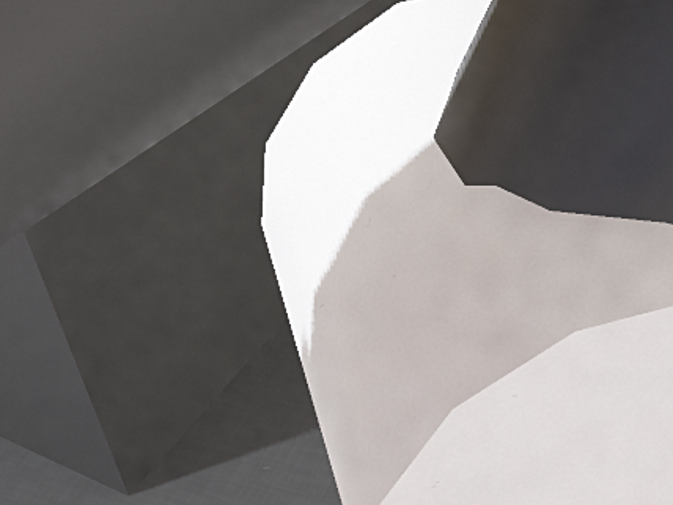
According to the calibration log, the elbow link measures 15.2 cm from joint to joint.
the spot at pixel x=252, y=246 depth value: 53.3 cm.
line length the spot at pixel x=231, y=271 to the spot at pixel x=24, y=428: 10.3 cm.
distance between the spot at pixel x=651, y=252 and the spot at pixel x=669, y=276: 0.6 cm.
